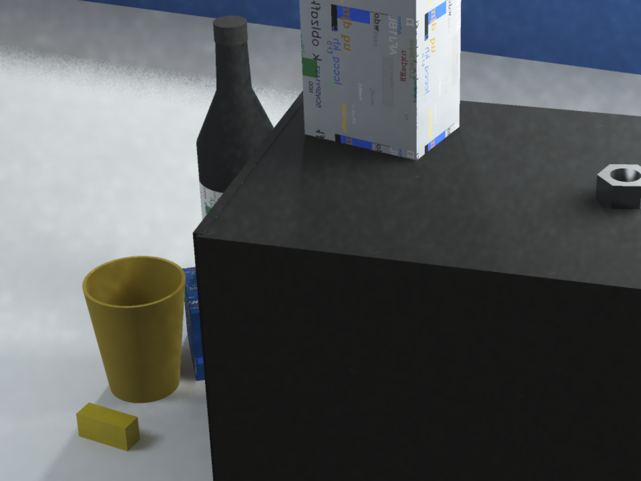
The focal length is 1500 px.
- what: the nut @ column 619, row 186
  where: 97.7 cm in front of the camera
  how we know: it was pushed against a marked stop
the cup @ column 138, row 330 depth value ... 129.3 cm
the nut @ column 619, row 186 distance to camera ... 97.7 cm
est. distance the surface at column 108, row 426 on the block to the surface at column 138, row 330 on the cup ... 8.6 cm
